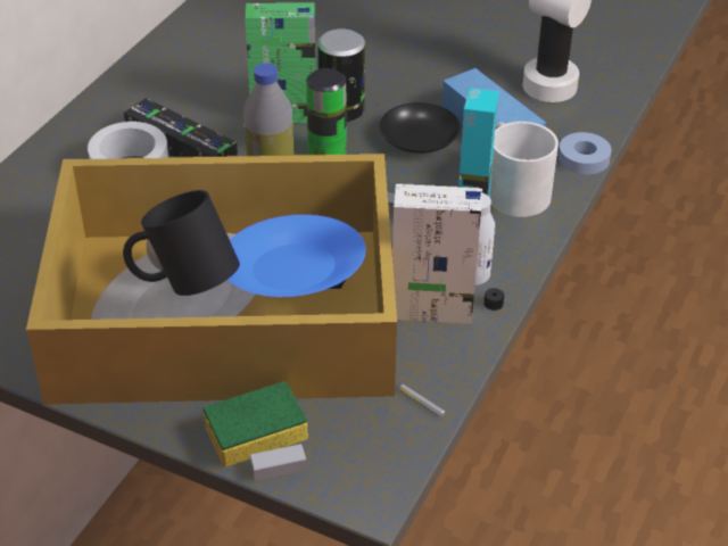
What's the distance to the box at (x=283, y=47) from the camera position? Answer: 1.82 meters.
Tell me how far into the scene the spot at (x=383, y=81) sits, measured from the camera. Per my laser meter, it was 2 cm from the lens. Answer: That 2 cm doesn't fit this picture. I'd estimate 1.99 meters.
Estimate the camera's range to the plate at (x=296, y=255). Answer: 1.58 meters.
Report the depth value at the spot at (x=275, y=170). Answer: 1.65 meters.
